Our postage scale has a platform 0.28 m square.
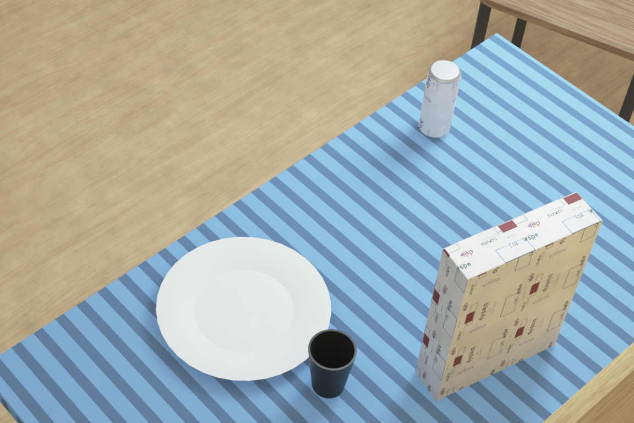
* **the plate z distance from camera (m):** 1.72
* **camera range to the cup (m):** 1.63
